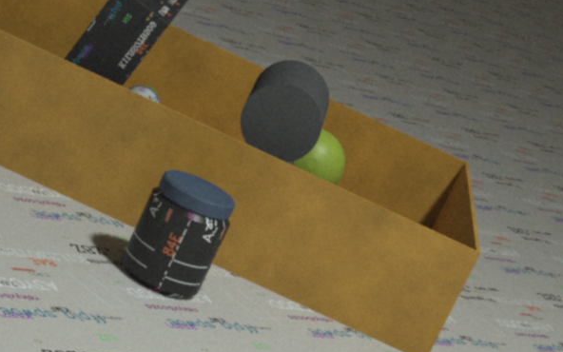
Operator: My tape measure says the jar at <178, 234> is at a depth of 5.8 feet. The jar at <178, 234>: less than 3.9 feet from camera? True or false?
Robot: false
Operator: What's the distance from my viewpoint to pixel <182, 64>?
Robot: 7.5 feet
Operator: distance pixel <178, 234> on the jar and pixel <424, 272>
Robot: 0.9 feet
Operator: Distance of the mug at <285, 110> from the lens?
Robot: 6.4 feet
